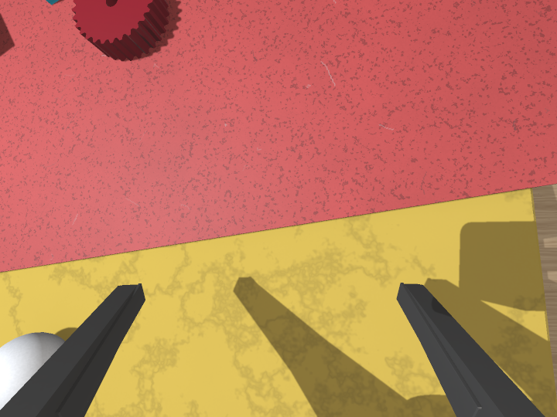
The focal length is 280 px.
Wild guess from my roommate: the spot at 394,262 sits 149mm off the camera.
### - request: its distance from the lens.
The spot at 394,262 has a depth from the camera of 115mm.

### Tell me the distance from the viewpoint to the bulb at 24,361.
In camera coordinates, the bulb at 24,361 has a depth of 112mm.

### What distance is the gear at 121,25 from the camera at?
Relative to the camera, the gear at 121,25 sits at a depth of 131mm.

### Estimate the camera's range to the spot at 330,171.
The range from the camera to the spot at 330,171 is 121mm.

